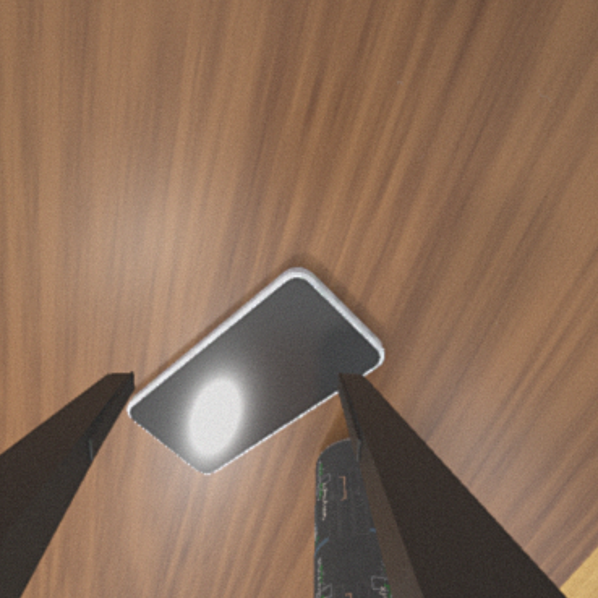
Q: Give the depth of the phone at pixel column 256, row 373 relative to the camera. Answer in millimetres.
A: 223 mm
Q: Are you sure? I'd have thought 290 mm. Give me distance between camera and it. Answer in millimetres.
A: 223 mm
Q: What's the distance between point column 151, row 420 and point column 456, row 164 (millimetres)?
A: 217 mm
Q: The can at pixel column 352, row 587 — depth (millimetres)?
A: 186 mm
